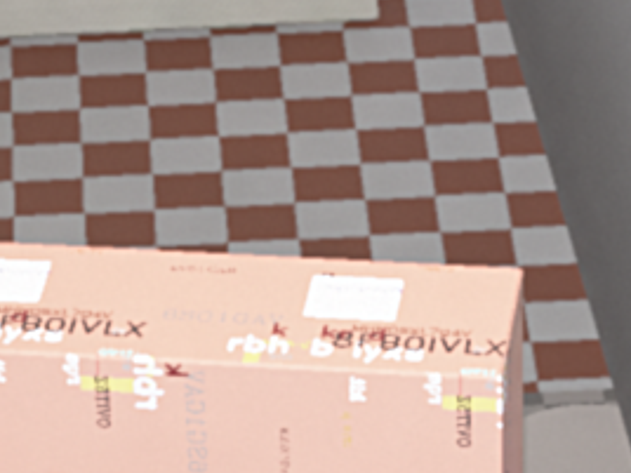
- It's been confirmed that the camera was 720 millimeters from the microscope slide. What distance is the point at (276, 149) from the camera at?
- About 3663 millimeters
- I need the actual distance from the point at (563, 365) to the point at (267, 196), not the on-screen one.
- About 290 millimeters
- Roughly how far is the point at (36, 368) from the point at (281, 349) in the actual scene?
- About 63 millimeters
